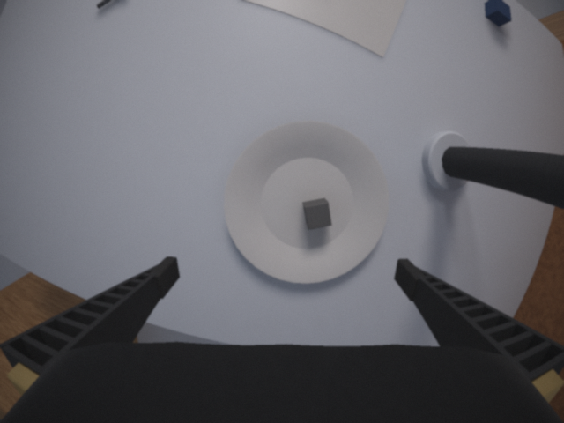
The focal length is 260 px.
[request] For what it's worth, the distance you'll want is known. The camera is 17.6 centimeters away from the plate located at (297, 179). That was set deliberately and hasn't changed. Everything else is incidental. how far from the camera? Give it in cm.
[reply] 17.6 centimeters
